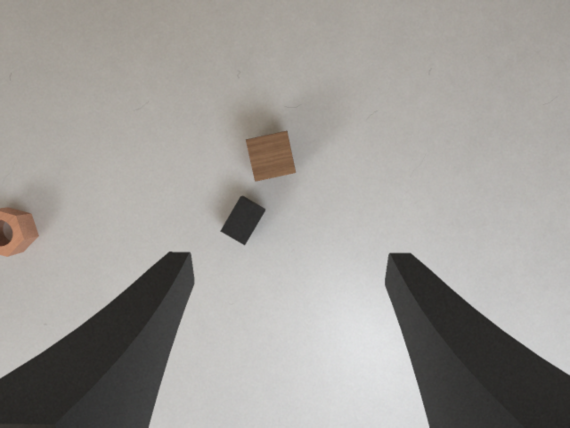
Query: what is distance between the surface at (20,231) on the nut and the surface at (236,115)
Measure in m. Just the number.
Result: 0.182
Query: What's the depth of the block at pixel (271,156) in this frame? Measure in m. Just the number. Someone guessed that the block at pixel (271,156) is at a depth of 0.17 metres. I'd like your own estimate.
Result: 0.246
